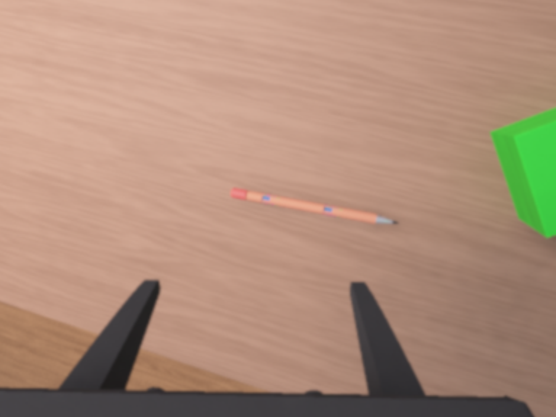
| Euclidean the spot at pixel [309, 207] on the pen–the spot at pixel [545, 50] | 197 millimetres |
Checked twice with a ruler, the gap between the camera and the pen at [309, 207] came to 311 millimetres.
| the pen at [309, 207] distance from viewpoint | 311 millimetres |
